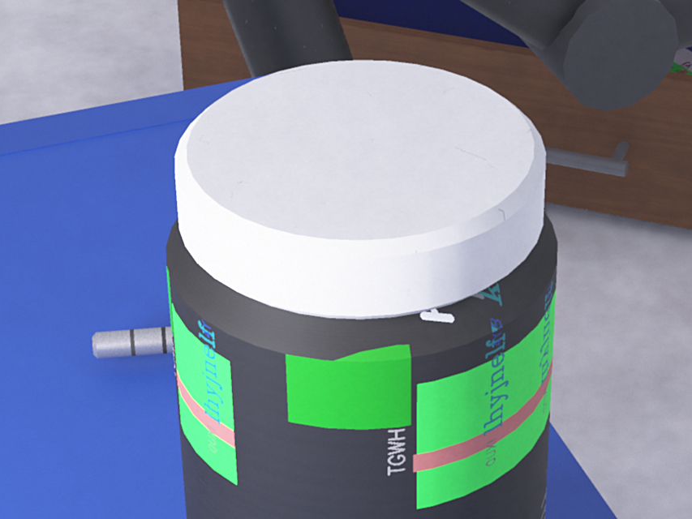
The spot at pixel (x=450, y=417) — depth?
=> 34 cm
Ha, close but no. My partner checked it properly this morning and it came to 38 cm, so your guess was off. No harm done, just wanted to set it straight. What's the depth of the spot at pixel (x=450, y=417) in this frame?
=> 38 cm
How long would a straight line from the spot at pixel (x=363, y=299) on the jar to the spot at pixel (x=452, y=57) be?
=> 130.8 cm
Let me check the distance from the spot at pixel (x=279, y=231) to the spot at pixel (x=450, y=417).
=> 4.9 cm
